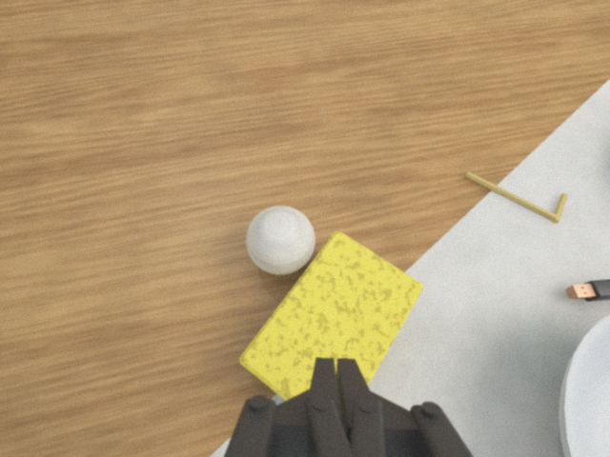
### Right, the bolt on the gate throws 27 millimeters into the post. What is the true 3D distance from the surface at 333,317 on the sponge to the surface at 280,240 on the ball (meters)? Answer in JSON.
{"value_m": 0.051}

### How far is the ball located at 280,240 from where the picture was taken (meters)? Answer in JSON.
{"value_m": 0.188}

